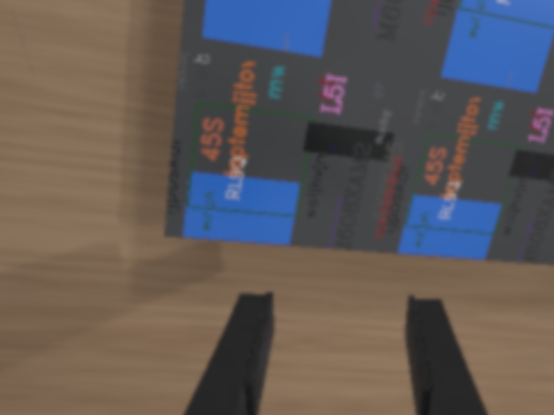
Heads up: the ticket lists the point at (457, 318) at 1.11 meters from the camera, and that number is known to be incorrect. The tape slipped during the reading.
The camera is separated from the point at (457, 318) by 0.237 meters.
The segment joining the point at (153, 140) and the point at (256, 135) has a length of 0.045 meters.
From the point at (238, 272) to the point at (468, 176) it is 0.101 meters.
